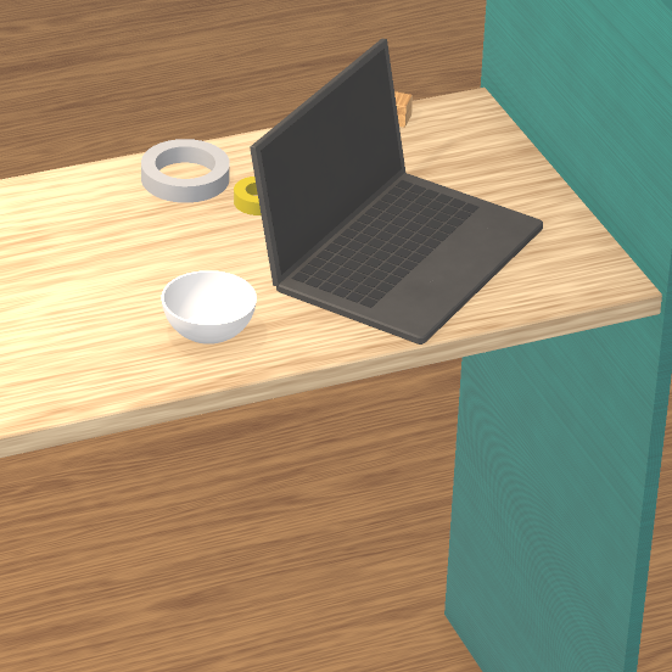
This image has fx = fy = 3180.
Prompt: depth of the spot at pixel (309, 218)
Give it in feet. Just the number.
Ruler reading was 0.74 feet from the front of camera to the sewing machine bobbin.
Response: 12.6

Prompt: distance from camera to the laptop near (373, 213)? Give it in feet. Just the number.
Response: 12.9

